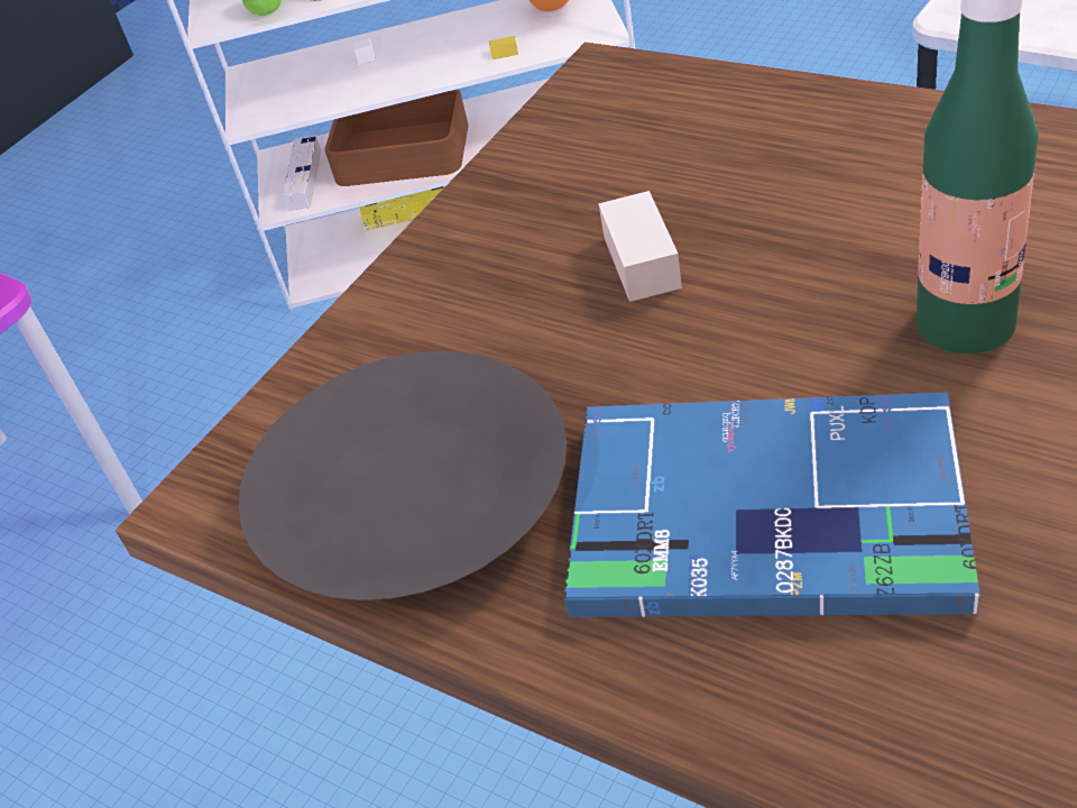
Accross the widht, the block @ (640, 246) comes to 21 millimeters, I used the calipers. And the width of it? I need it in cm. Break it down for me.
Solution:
Real span: about 2.1 cm (from the question)
There's nothing to calculate: the width is 2.1 cm.
